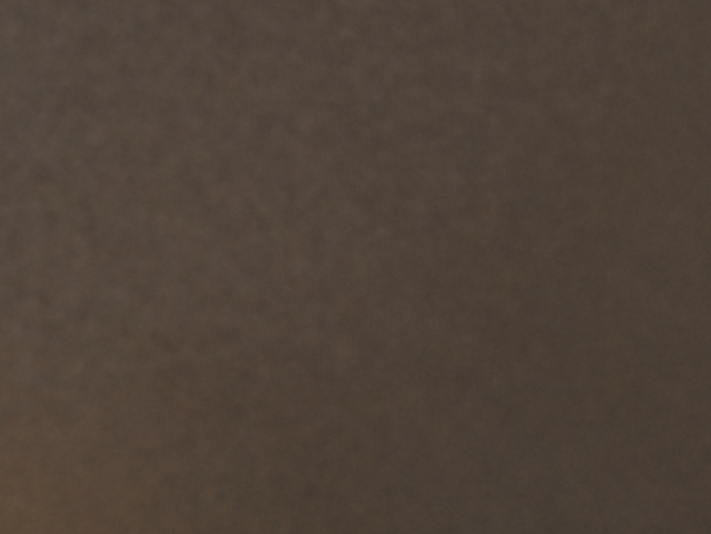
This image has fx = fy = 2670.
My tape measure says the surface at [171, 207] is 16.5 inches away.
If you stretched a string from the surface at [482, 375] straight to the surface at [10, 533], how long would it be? 4.6 inches
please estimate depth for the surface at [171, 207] The depth is 16.5 inches.
